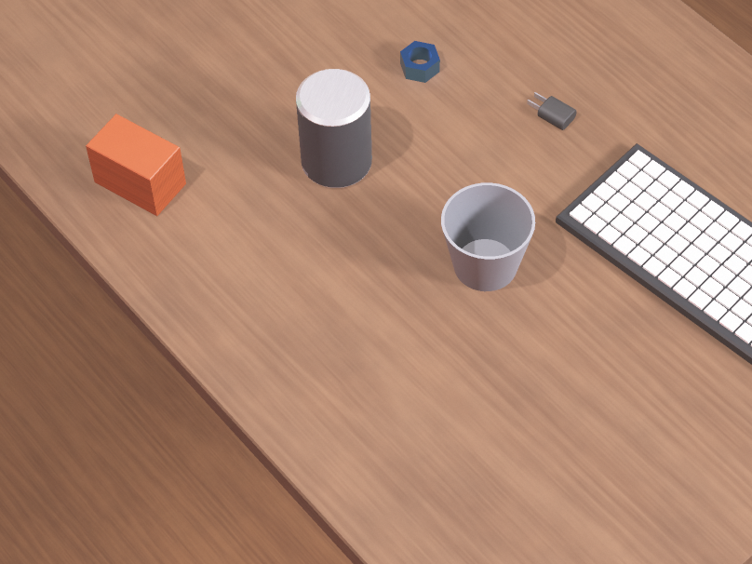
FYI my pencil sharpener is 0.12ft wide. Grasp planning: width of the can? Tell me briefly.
0.2ft
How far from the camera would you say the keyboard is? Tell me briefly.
Looks like 5.7ft.
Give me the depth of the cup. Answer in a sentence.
Its depth is about 5.9ft.
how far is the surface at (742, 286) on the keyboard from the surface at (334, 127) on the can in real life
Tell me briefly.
Close to 1.4ft.
